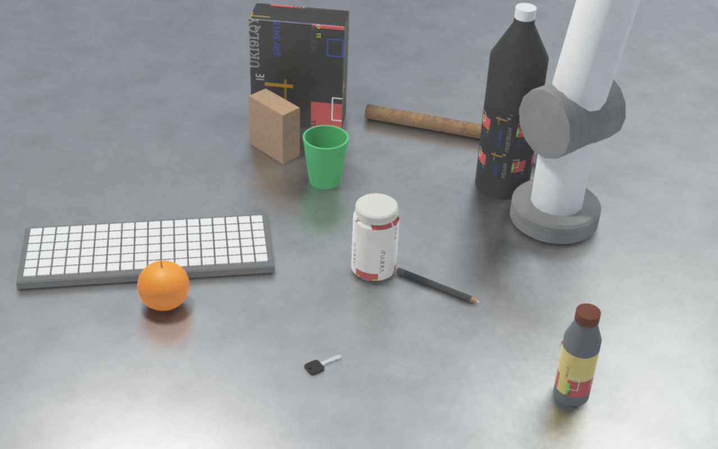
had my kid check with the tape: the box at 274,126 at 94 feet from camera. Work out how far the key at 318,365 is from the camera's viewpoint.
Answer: 4.6 feet
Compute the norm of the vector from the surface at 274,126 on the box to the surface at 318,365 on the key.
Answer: 1.6 feet
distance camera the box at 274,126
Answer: Roughly 5.7 feet. The 94 feet figure must have the wrong number or unit.
